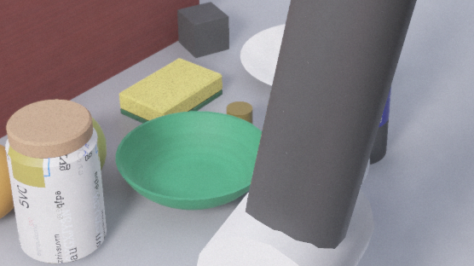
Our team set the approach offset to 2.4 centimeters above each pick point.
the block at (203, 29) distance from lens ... 110 centimeters.
